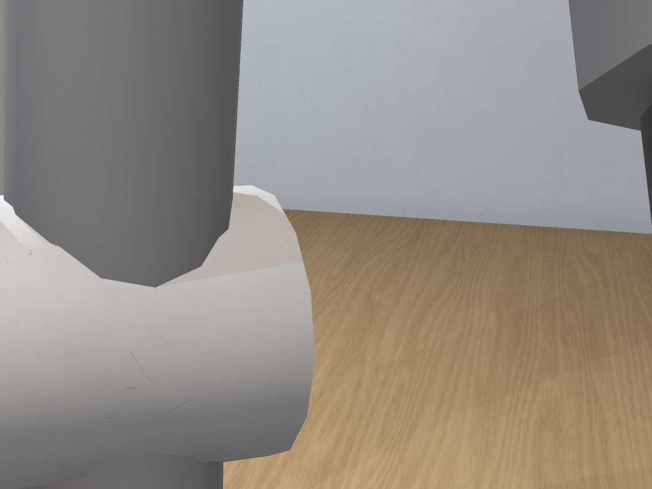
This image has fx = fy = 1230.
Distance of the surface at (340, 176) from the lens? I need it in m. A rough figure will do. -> Roughly 1.62 m
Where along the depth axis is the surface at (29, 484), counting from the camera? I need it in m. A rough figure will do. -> Roughly 0.44 m
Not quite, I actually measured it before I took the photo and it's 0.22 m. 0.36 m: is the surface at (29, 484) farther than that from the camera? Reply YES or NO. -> NO
